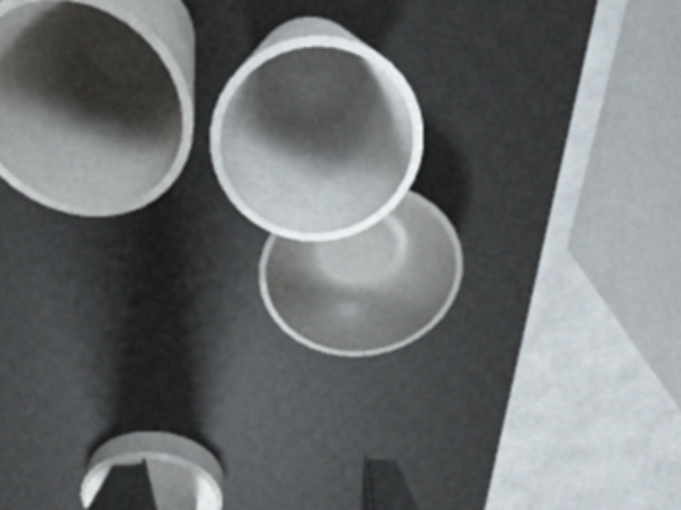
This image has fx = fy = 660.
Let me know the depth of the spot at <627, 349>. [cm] 122.6
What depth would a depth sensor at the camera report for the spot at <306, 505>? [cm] 45.1
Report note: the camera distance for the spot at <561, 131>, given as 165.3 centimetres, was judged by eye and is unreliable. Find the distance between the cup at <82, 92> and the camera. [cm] 27
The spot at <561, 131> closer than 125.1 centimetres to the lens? yes
